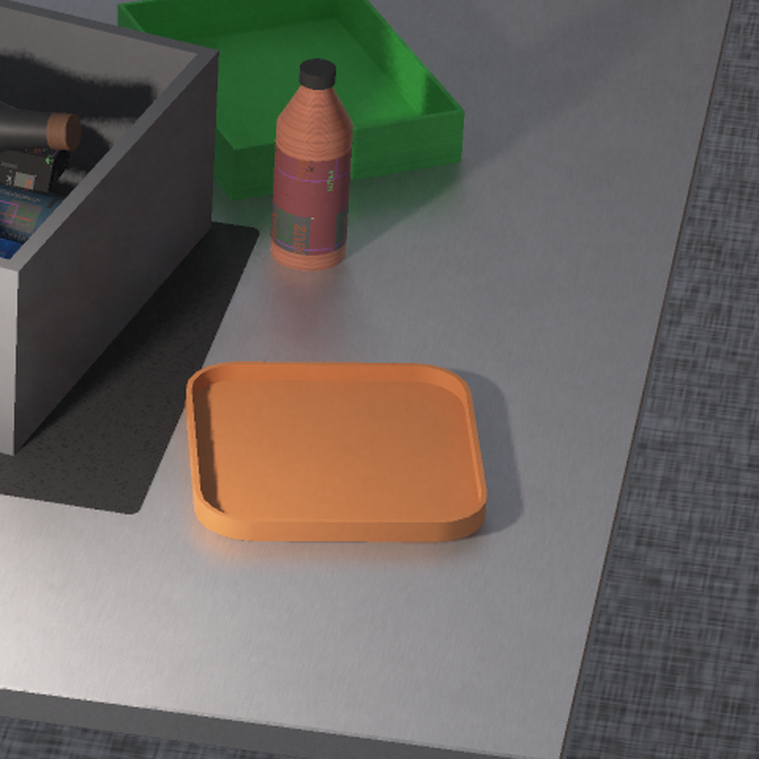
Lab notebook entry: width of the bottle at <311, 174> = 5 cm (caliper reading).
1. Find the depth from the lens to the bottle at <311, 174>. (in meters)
4.32 meters
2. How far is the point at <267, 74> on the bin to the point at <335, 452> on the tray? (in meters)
0.5 meters
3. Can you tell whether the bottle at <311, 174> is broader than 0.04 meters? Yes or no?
yes
